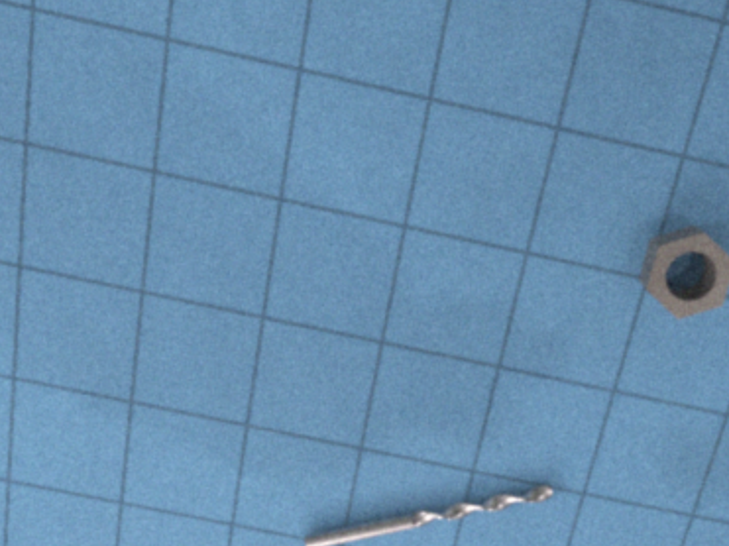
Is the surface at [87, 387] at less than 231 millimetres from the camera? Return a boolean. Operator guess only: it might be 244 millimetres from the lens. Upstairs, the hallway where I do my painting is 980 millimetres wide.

True

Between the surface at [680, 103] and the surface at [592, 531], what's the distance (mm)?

99

